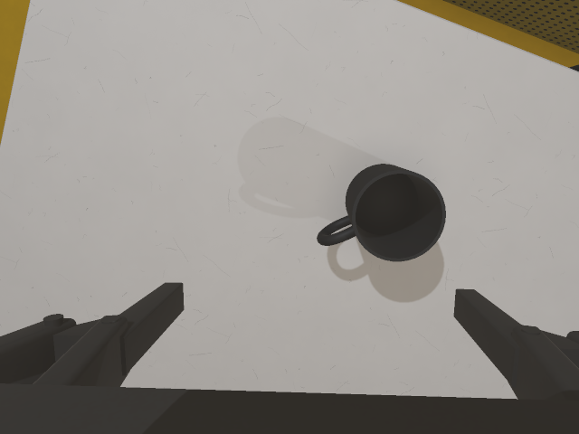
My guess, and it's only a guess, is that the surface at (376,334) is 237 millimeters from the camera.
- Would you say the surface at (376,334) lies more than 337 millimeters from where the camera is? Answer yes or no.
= yes
